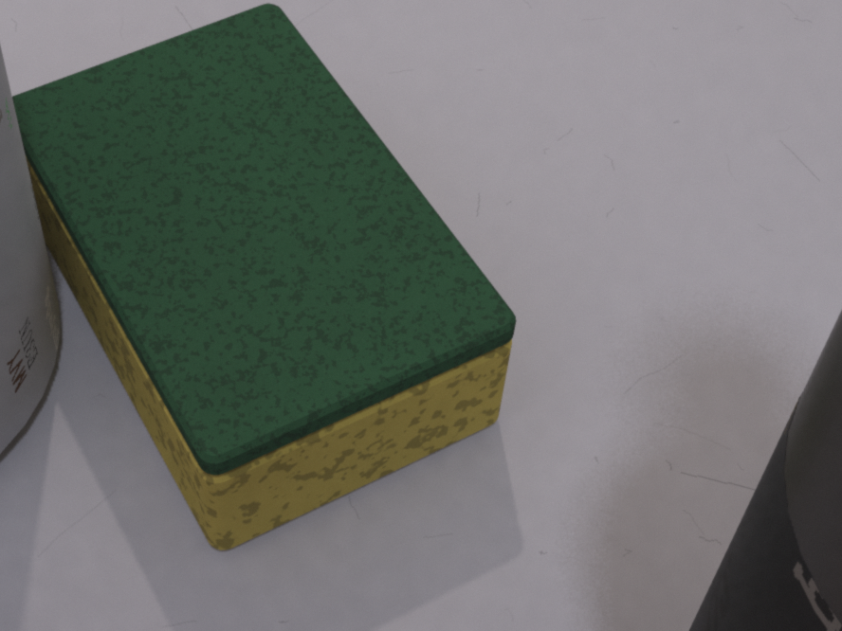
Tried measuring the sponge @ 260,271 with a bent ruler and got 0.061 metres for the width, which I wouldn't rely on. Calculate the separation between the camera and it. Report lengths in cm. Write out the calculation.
Actual size ~ 7.1 cm
Endpoints: (100, 342), (408, 175)
Apparent size = sqrt((408 - 100)**2 + (342 - 175)**2) = 350 px
Focal length ~ 1500 px
Distance from the camera = focal length * actual size / apparent size = 1500 * 7.1 / 350 = 30.4 cm
